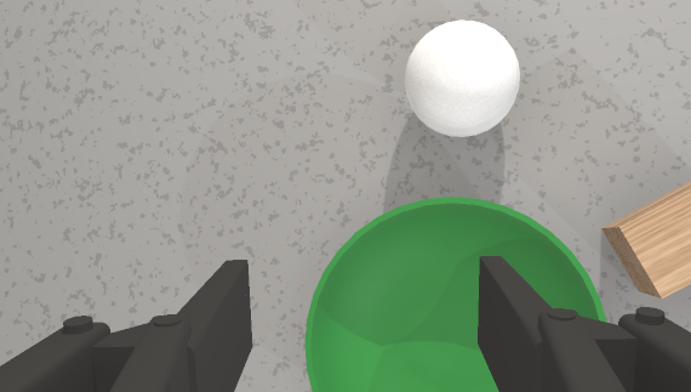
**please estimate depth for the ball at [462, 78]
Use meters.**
0.286

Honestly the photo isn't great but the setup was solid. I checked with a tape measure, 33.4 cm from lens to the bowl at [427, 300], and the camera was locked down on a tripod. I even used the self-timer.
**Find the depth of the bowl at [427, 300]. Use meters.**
0.334

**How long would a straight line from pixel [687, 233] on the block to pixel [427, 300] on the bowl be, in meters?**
0.13

